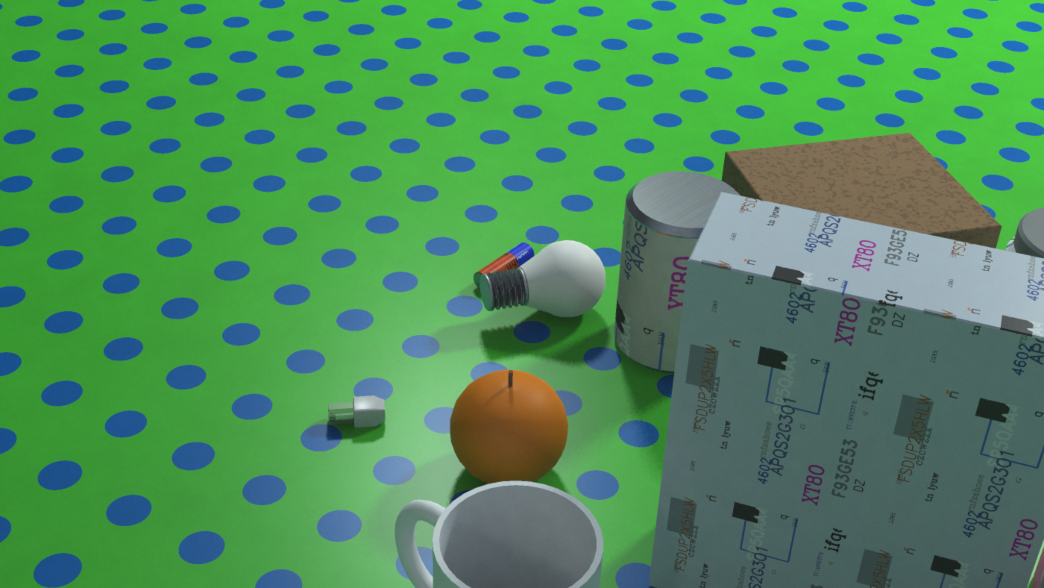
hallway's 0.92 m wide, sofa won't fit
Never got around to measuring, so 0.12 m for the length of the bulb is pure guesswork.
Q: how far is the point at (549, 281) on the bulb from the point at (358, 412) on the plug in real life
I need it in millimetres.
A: 157
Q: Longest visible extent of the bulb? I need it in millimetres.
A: 81
